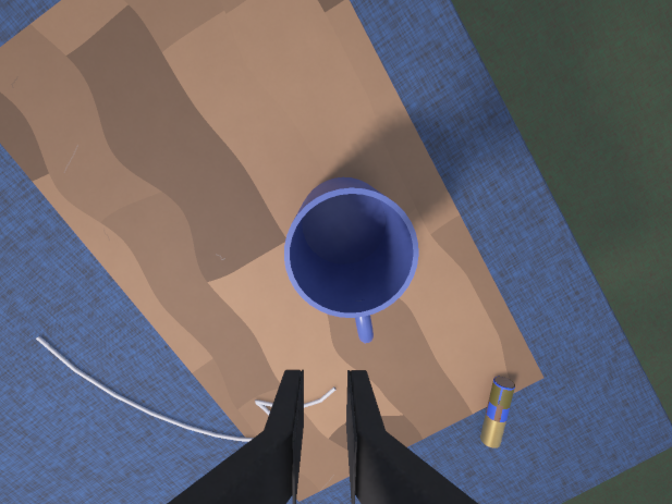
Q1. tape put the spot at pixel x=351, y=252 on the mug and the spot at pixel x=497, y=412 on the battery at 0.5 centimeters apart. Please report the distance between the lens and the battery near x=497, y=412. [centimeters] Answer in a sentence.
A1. I'd say 32.1 centimeters.

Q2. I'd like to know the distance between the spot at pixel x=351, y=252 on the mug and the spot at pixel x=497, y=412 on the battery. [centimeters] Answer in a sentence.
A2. 0.5 centimeters can't be right. It looks like about 19.9 centimeters.

